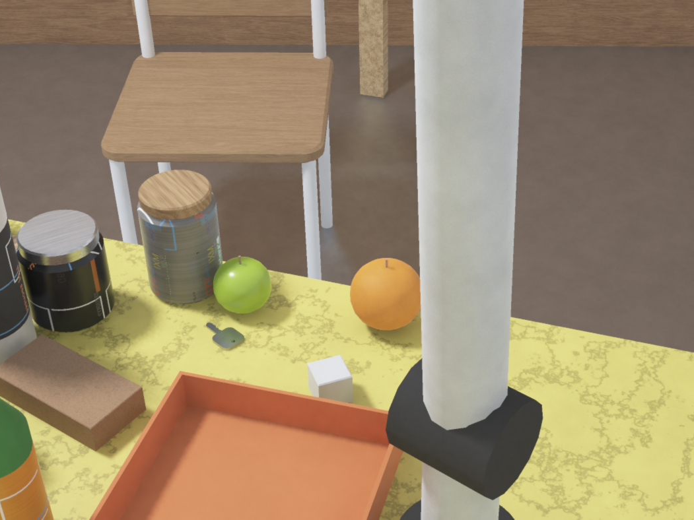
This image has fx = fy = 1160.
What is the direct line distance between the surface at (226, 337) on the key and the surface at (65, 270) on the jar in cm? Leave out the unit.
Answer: 17.6
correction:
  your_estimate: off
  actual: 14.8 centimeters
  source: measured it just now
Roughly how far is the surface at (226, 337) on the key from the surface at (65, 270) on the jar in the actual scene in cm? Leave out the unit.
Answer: 14.8
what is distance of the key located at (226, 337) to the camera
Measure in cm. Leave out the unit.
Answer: 101.8
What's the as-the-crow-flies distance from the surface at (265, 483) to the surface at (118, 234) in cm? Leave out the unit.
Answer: 156.4
